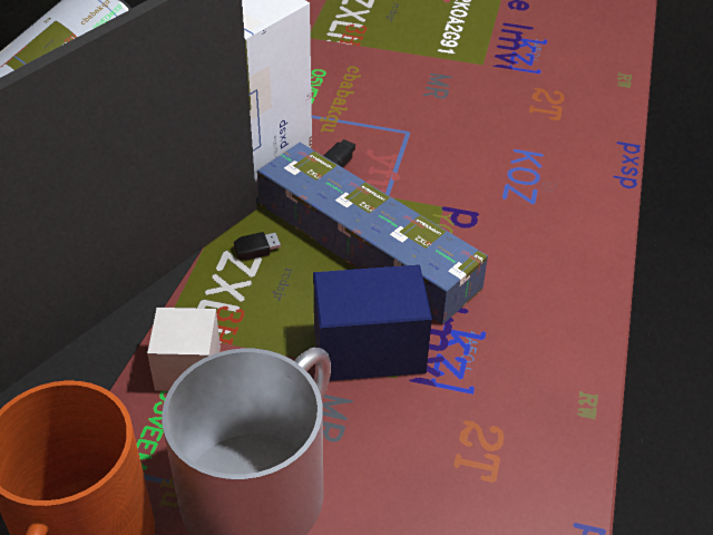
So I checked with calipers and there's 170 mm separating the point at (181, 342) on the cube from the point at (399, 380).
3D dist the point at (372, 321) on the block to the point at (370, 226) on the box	128 mm.
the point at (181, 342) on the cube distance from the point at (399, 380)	170 mm.
